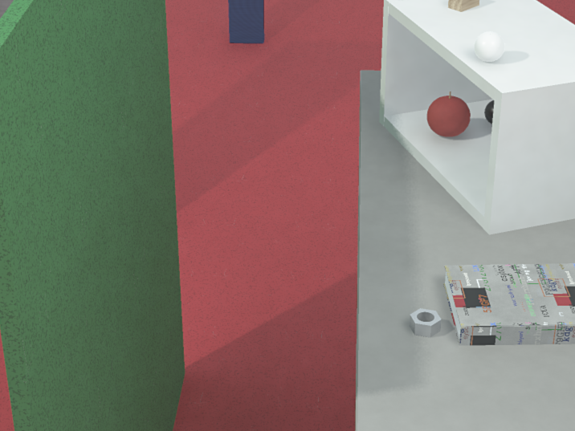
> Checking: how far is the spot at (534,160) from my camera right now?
1.6 meters.
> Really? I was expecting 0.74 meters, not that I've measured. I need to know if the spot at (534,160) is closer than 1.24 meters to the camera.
No.
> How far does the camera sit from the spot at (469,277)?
1.5 meters.
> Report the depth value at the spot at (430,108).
1.83 meters.
